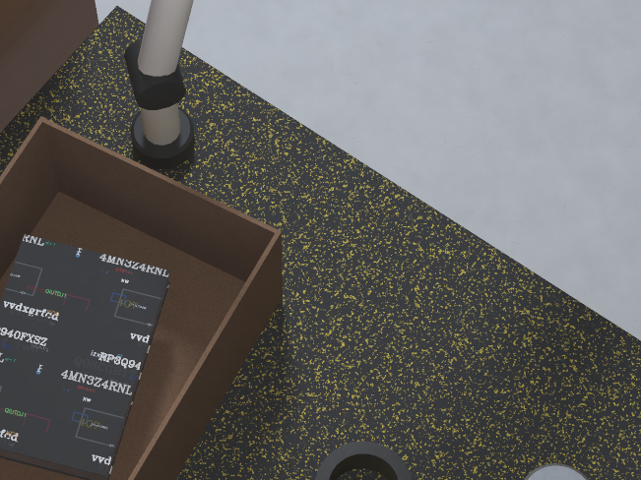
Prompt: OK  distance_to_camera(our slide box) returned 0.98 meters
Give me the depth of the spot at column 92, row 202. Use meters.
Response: ~2.31 meters

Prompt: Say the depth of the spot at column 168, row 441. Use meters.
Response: ~2.07 meters

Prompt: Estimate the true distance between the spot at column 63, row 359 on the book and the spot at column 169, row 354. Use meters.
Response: ~0.15 meters

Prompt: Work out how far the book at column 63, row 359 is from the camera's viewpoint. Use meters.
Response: ~2.13 meters

